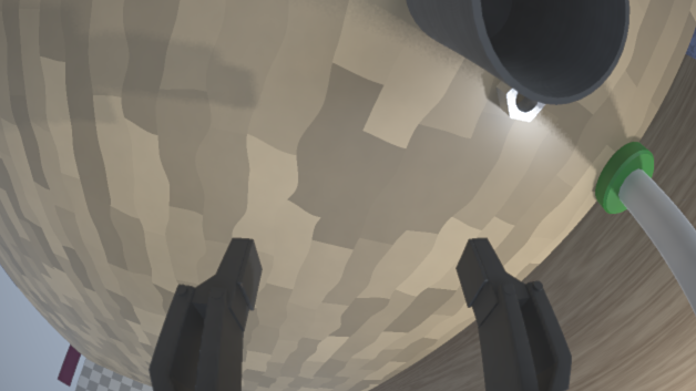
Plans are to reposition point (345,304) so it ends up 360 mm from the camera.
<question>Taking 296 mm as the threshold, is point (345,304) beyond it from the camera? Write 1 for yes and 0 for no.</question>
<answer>1</answer>
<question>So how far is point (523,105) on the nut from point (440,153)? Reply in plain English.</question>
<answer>I get 77 mm.</answer>
